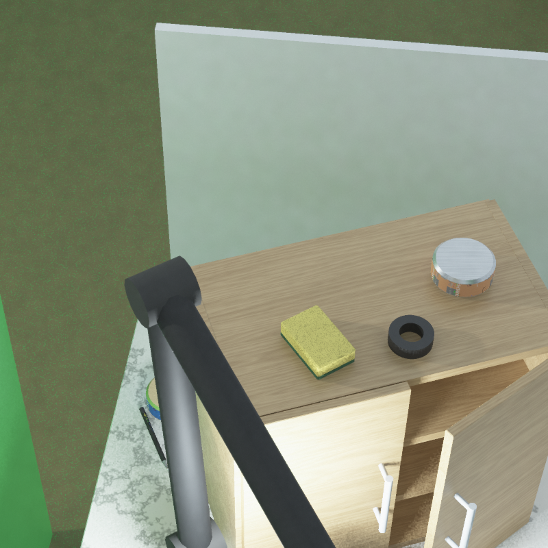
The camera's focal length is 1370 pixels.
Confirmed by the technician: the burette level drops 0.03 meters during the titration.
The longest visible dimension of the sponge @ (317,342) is 0.09 meters.
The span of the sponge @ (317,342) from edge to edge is 0.06 meters.
